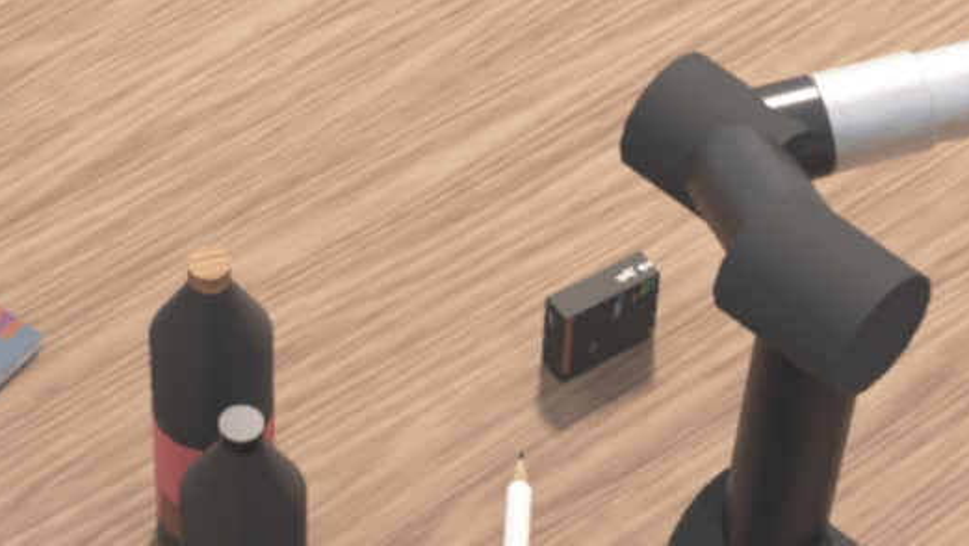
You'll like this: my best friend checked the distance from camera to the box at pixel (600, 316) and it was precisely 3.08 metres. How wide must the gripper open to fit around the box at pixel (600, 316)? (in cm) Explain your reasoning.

Distance from the camera = 308.0 cm (your figure)
Endpoints: (543, 345), (658, 288)
Size in the image = √((658 − 543)² + (345 − 288)²) = 128 px
Focal length ≈ 4040 px
Physical size = distance from the camera × size in the image ÷ focal length = 308.0 × 128 ÷ 4040 = 9.8 cm
